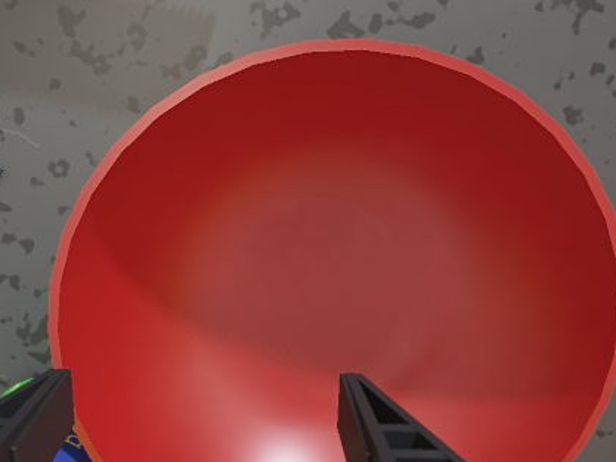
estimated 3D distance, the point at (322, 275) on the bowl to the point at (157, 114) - 10.2 cm.
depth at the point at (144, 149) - 17 cm.
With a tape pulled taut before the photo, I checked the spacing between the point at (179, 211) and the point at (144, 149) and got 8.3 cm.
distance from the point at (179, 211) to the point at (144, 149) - 8.3 cm.
